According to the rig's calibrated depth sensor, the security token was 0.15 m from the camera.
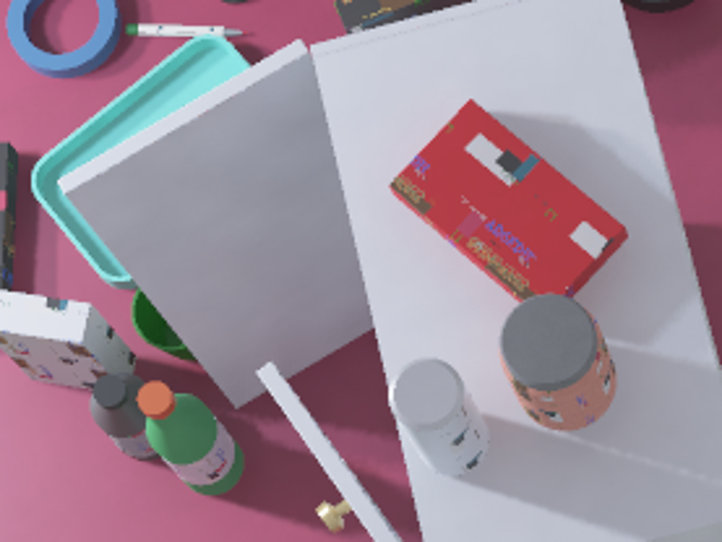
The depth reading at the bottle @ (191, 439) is 3.02 m.
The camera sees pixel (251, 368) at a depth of 3.12 m.
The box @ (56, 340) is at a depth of 3.06 m.
